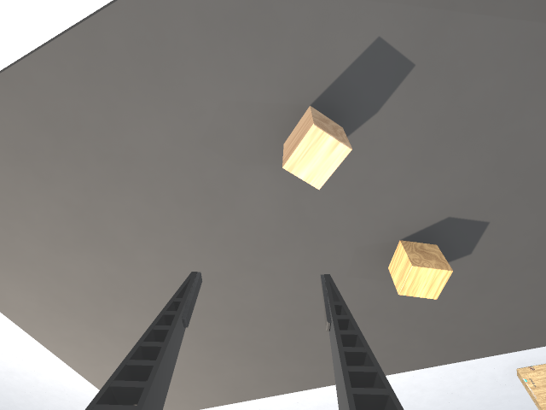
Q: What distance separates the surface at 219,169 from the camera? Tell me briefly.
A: The distance from the camera to the surface at 219,169 is 300 millimetres.
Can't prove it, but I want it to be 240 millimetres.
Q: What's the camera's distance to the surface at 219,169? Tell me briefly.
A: The range from the camera to the surface at 219,169 is 300 millimetres.
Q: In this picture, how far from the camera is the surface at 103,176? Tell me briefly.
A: The range from the camera to the surface at 103,176 is 310 millimetres.
